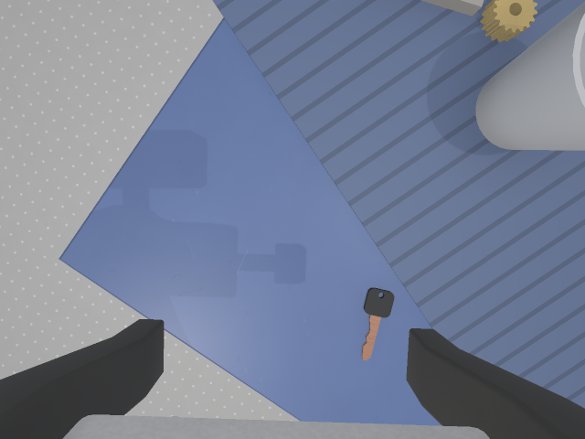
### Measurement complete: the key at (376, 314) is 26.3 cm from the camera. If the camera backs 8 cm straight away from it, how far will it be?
34.3 cm

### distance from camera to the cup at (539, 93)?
18.1 cm

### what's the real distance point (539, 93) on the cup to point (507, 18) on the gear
8.8 cm

